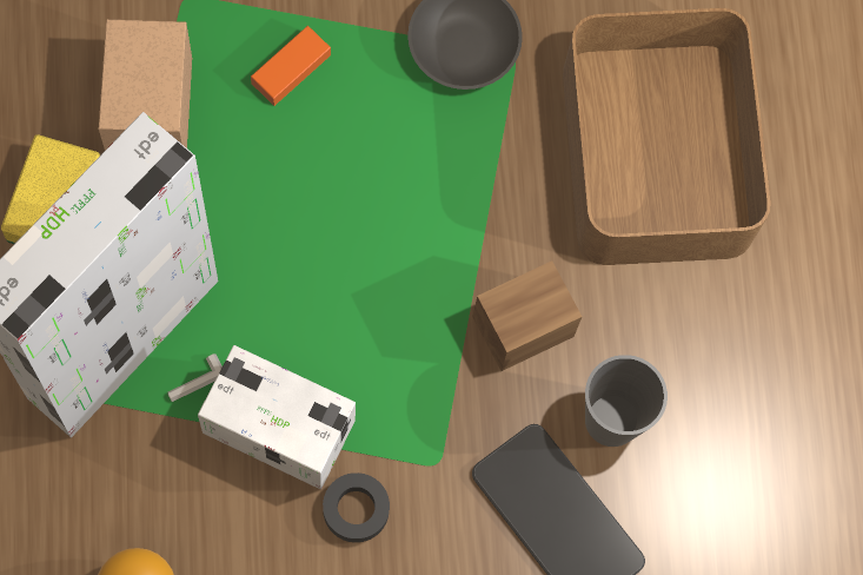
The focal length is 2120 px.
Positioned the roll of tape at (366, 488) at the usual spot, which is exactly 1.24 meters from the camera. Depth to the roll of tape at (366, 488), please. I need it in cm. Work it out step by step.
Depth = 124.0 cm (given)
There's nothing to calculate: the depth is 124.0 cm.
